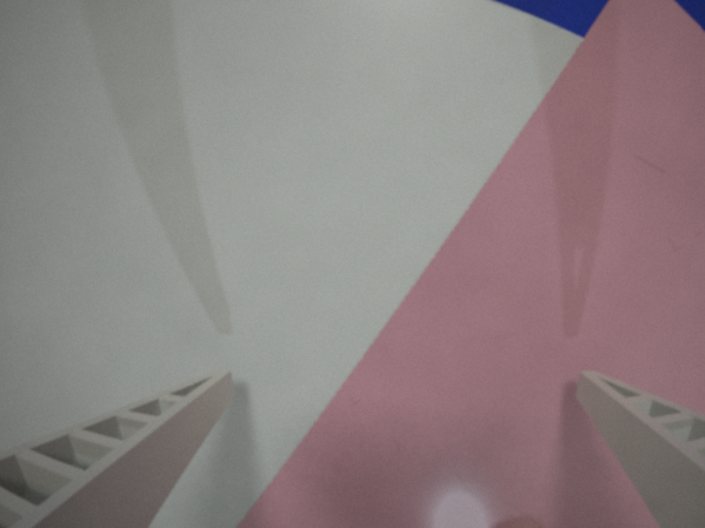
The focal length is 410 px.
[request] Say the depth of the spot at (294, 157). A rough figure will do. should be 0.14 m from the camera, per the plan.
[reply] 0.12 m
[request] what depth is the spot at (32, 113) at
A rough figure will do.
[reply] 0.13 m
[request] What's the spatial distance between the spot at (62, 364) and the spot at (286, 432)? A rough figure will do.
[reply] 0.11 m
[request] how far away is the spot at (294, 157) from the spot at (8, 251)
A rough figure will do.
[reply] 0.14 m
